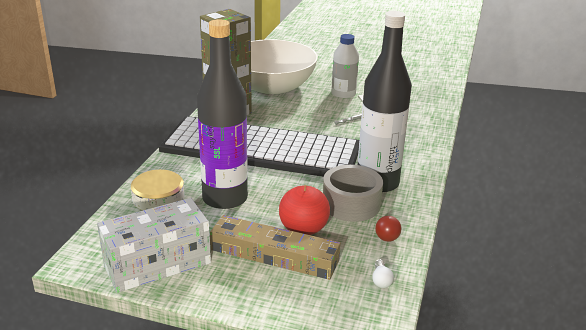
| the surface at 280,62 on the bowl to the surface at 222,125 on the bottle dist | 577mm. |
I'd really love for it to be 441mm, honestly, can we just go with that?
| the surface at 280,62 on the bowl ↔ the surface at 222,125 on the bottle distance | 577mm. |
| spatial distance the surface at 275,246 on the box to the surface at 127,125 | 2295mm. |
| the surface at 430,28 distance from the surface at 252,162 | 880mm. |
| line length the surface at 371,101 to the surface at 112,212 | 452mm. |
